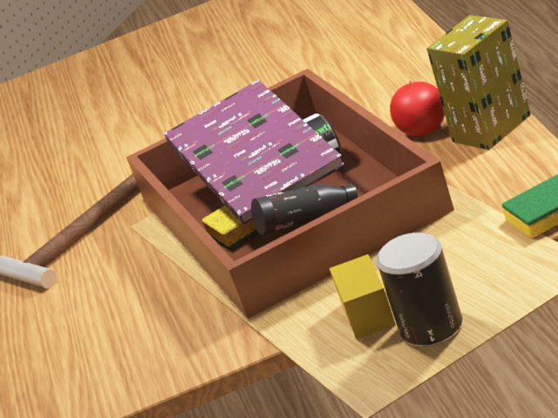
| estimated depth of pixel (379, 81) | 222 cm. |
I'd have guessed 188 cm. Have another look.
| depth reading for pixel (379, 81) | 222 cm. |
